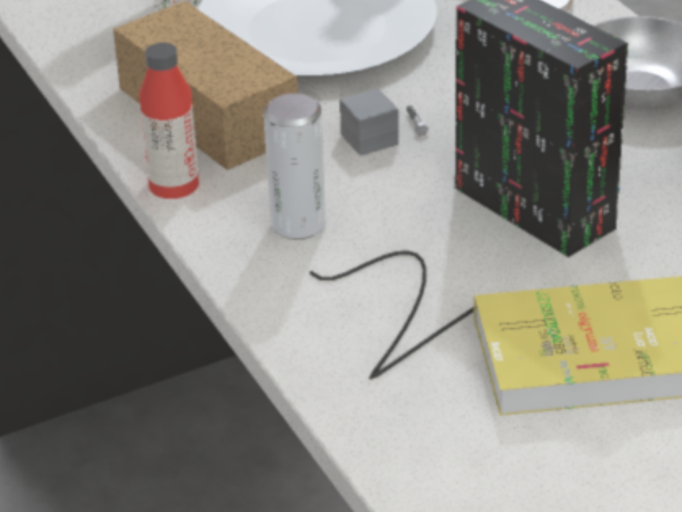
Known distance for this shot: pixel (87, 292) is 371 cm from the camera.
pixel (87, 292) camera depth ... 371 cm.
